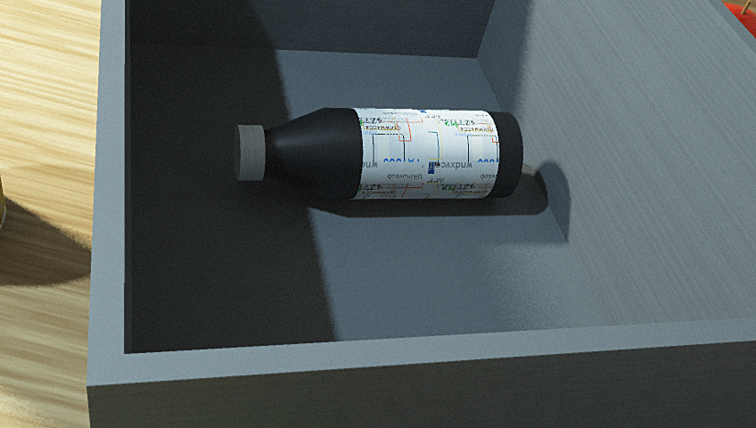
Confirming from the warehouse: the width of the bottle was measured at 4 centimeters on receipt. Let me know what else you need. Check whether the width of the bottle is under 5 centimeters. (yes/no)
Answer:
yes
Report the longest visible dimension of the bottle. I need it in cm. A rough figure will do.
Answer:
roughly 13 centimeters
